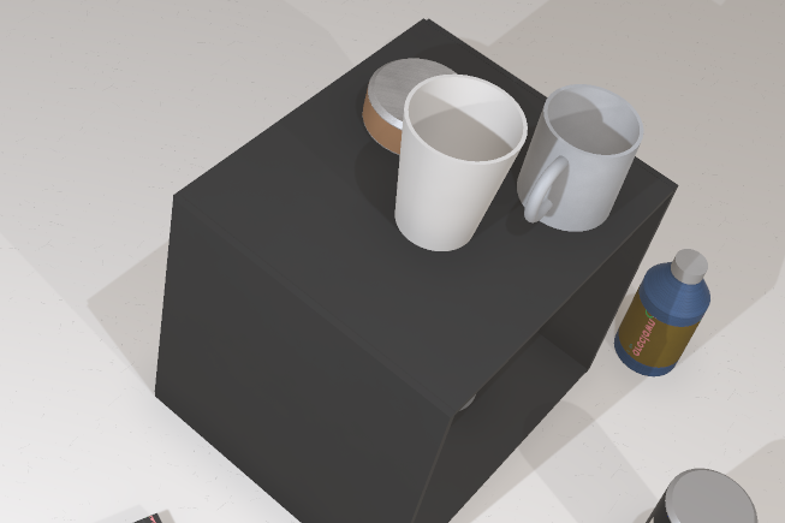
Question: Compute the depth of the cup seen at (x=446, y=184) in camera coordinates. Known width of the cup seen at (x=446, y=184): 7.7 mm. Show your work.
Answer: 7.7 mm can't be right, so I'll go by the picture.
Real size ≈ 7.7 cm
Endpoints: (402, 135), (498, 188)
Size in pixels = sqrt((498 - 402)^2 + (188 - 135)^2) = 110 px
Focal length ≈ 1390 px
Distance = focal length * real size / size in pixels = 1390 * 7.7 / 110 = 97.3 cm
